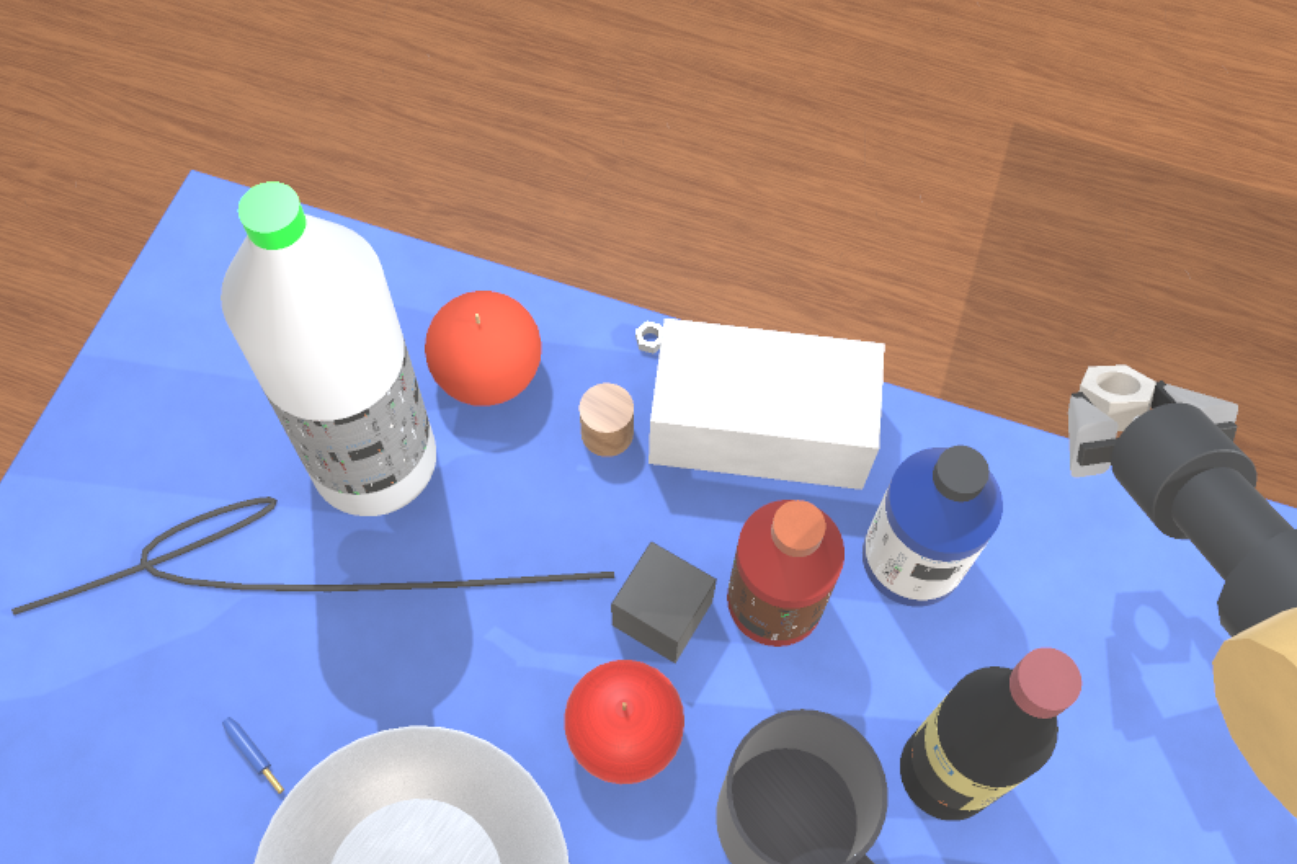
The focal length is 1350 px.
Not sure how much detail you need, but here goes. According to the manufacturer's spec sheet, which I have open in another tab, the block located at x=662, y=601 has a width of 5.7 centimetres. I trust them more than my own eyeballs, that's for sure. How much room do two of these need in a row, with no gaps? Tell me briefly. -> That would be 11.4 centimetres.
